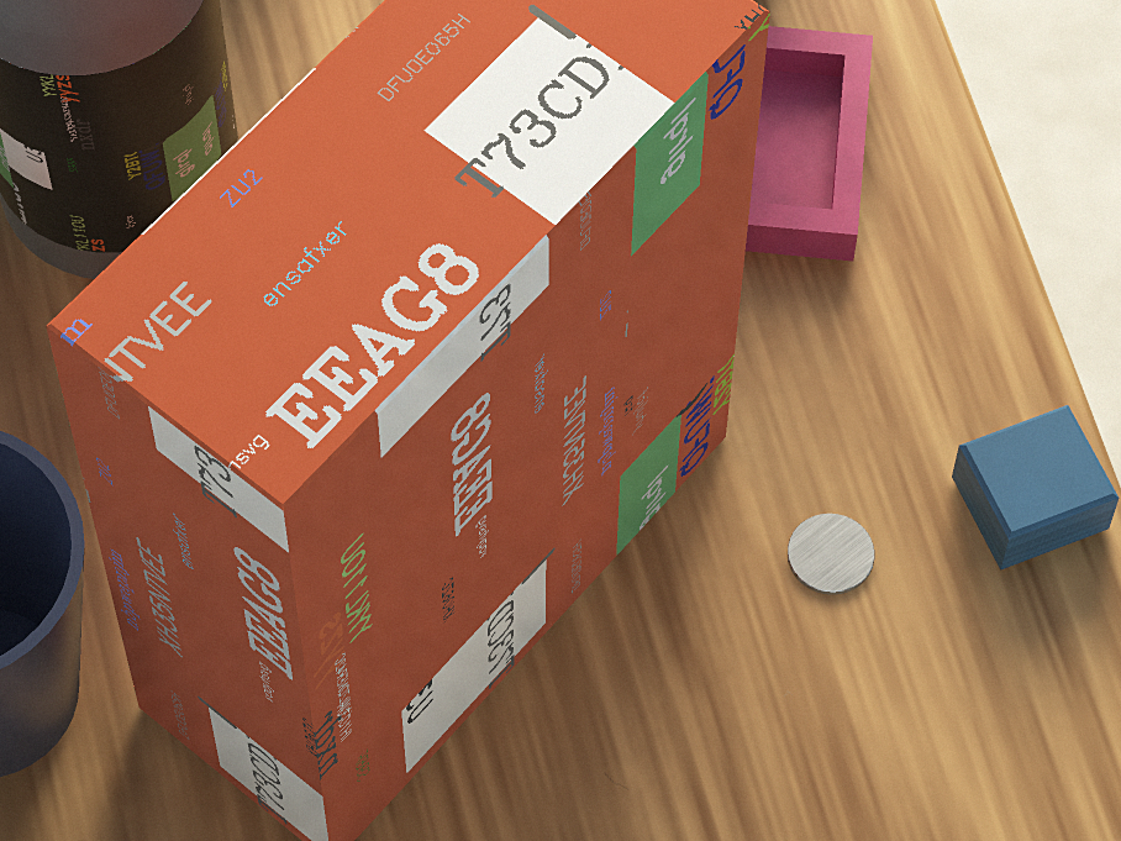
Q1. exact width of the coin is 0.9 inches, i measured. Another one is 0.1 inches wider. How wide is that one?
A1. 1 inch

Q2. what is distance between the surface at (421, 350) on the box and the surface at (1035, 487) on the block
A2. 9.7 inches

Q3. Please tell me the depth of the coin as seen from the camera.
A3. 37.1 inches

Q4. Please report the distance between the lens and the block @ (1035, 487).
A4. 36.6 inches

